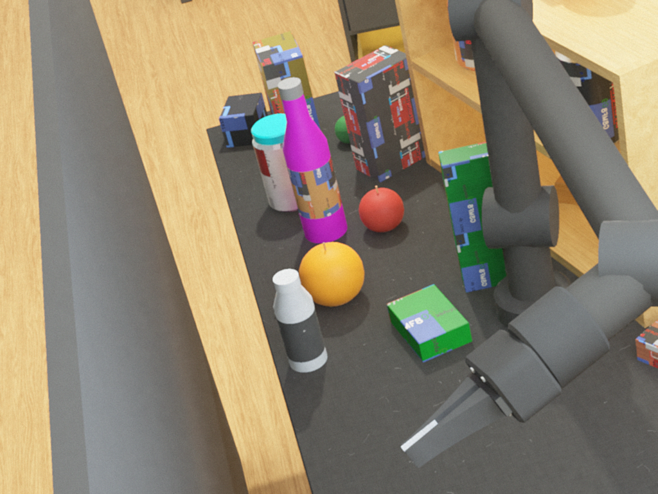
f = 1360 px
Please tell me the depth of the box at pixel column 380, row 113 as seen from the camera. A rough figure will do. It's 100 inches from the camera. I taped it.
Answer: 100 inches
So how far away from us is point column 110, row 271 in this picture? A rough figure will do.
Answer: 62 inches
